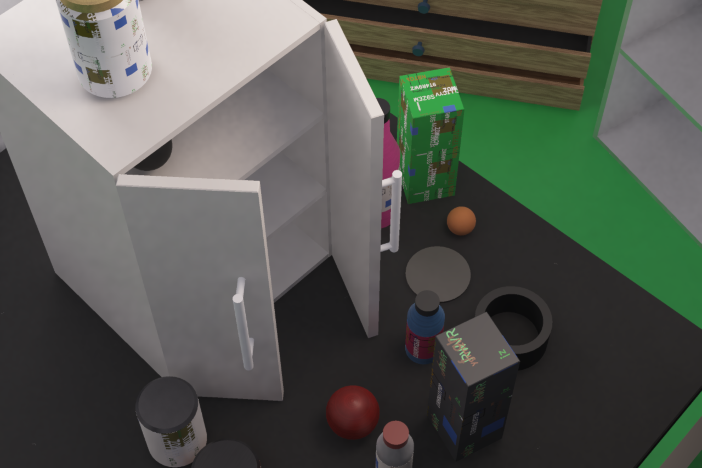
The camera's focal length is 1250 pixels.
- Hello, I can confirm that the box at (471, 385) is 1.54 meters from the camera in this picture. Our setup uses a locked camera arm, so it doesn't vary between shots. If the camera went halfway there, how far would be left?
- 0.77 meters.
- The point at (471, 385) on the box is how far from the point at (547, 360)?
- 0.31 meters.
